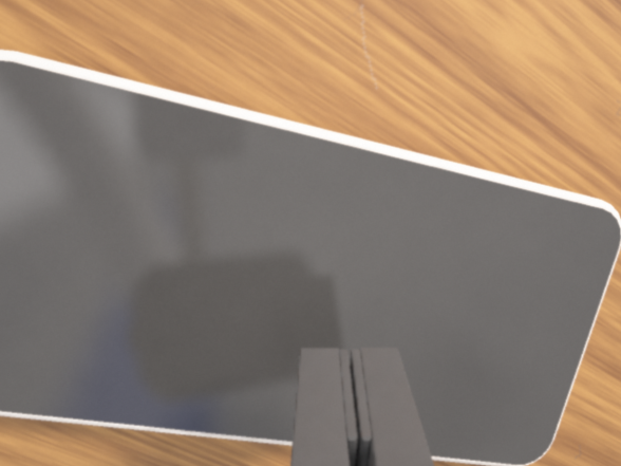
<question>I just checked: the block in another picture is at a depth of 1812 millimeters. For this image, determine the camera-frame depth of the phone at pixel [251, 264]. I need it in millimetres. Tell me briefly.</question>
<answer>Looks like 117 millimeters.</answer>
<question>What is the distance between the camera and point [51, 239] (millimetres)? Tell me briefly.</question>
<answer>107 millimeters.</answer>
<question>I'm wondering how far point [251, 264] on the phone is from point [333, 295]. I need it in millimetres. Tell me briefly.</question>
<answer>21 millimeters or so.</answer>
